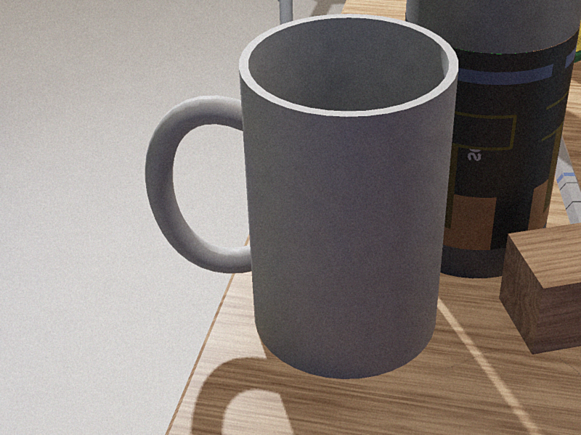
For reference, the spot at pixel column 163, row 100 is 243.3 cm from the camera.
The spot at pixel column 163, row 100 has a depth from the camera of 243.3 cm.
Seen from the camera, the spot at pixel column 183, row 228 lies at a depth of 42.8 cm.
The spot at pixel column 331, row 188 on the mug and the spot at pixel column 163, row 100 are 211.6 cm apart.
